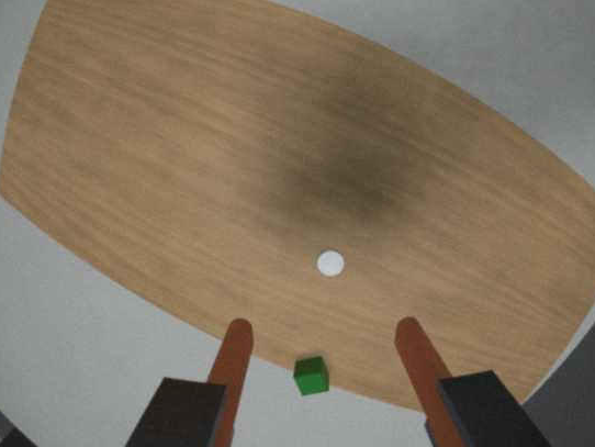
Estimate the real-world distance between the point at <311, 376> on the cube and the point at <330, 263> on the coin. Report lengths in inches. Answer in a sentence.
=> The point at <311, 376> on the cube and the point at <330, 263> on the coin are 3.9 inches apart.
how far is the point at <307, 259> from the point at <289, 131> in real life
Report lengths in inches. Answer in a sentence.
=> The vector from the point at <289, 131> to the point at <307, 259> has a length of 3.9 inches.
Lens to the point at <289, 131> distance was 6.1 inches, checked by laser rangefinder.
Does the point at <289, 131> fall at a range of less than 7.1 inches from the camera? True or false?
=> True.
